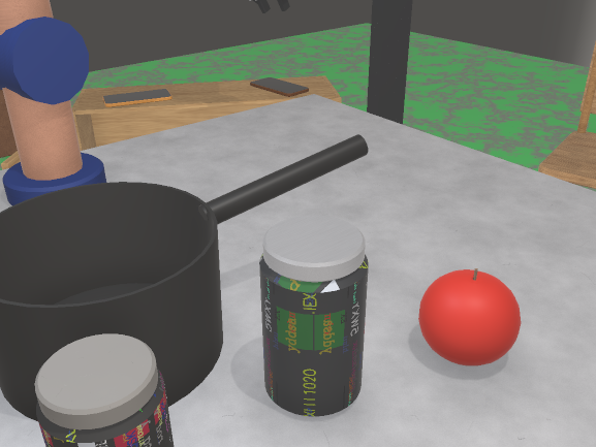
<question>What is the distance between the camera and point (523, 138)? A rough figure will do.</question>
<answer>3.41 m</answer>
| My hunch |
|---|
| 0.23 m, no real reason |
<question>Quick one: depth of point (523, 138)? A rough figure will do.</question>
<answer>3.41 m</answer>
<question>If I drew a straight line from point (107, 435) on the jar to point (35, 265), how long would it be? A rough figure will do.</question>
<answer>0.28 m</answer>
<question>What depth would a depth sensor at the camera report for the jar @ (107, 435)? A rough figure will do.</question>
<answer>0.33 m</answer>
